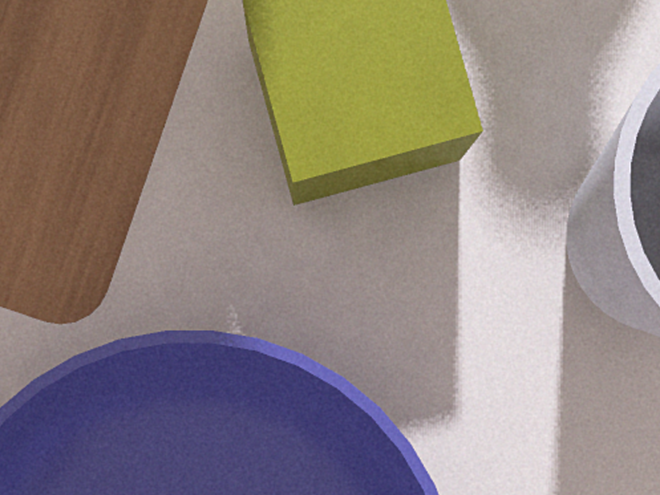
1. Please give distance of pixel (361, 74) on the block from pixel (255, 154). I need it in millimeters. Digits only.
53
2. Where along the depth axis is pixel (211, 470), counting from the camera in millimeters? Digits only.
348
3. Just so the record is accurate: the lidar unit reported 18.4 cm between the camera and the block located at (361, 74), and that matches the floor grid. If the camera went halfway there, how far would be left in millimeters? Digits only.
92
